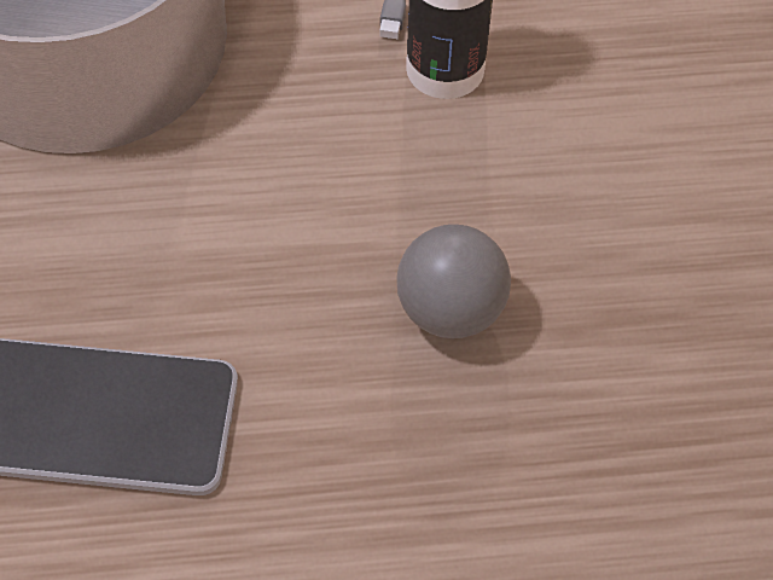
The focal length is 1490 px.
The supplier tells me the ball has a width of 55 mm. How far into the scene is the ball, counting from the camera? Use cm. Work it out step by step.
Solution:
True span = 5.5 cm (your figure)
Endpoints: (396, 280), (510, 280)
Apparent span = 510 - 396 = 114 px
Distance = focal length * true span / apparent span = 1490 * 5.5 / 114 = 71.9 cm
